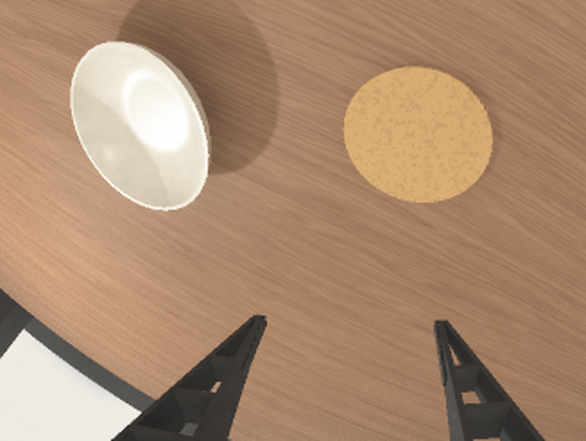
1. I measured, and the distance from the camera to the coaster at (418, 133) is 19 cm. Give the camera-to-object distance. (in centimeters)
19 cm.
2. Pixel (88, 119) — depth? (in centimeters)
25 cm.
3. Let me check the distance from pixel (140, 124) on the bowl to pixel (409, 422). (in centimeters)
38 cm.
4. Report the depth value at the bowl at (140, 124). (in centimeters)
26 cm.
